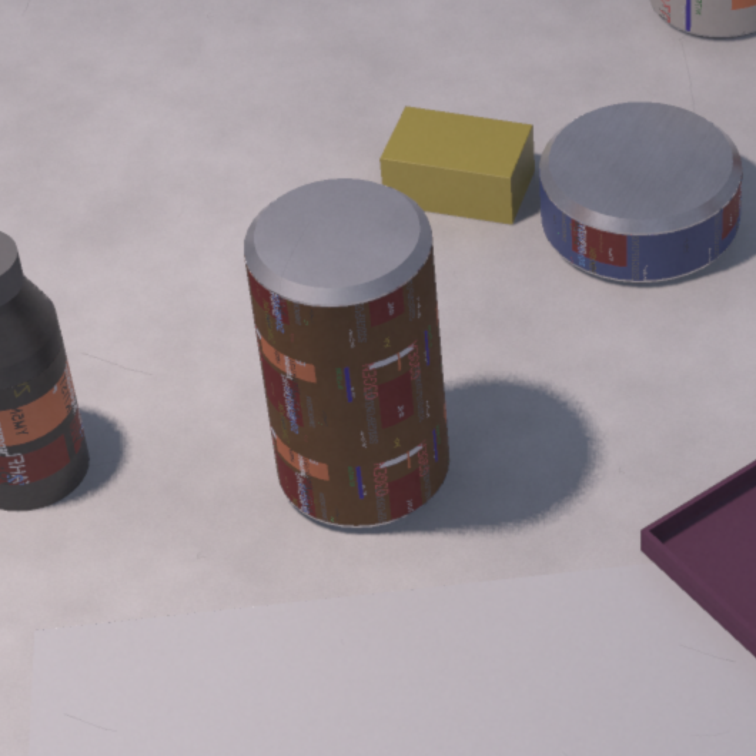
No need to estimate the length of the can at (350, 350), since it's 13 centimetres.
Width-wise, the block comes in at 4.4 centimetres.
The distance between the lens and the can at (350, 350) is 80.9 centimetres.
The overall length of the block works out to 6.4 centimetres.
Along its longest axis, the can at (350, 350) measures 13 centimetres.
